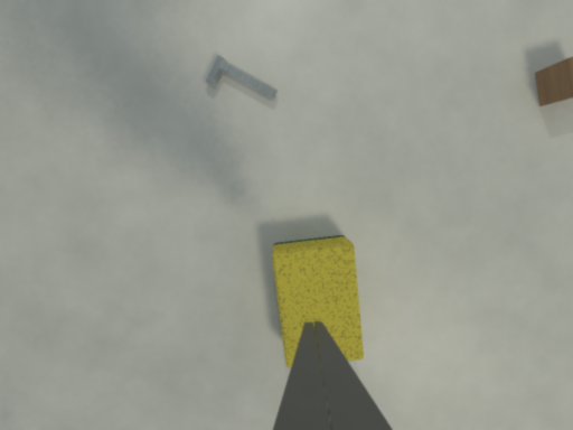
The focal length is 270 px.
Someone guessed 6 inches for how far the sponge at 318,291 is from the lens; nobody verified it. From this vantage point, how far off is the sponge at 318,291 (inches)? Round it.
8
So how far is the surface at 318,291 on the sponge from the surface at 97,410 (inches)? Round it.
9
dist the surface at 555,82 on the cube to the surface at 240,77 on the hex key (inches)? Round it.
9
